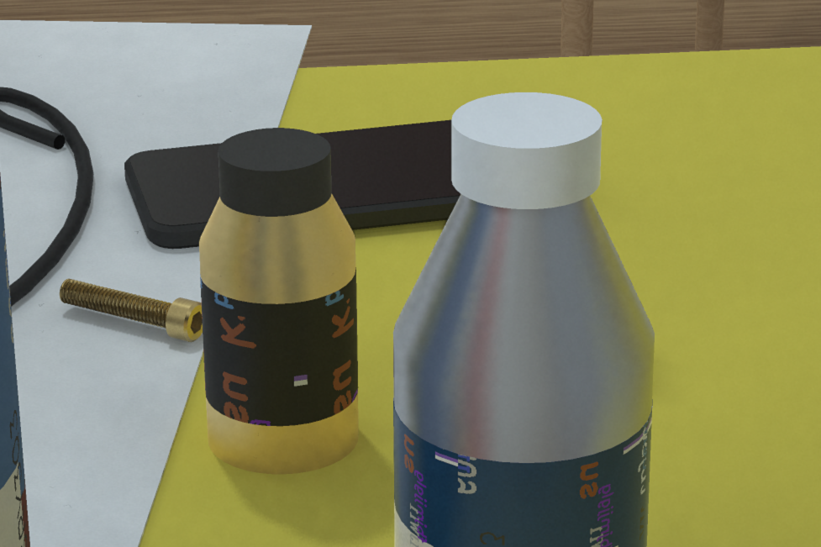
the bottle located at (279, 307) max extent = 9.4 centimetres
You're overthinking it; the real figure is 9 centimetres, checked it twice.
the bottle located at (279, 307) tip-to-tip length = 9 centimetres
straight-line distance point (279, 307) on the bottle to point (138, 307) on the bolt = 10.2 centimetres
